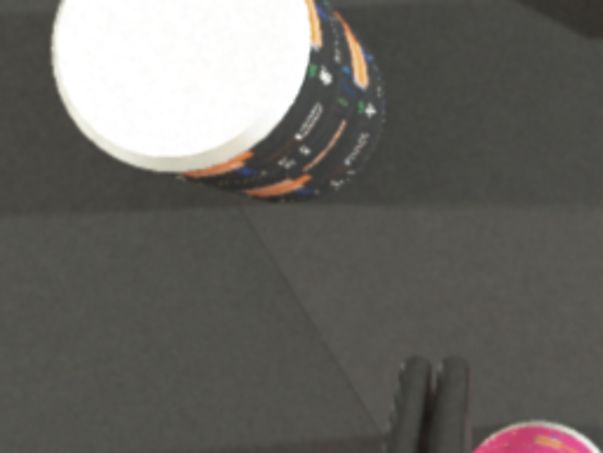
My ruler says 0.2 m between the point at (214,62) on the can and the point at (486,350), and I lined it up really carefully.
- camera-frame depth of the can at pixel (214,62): 0.41 m
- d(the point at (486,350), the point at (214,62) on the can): 0.2 m
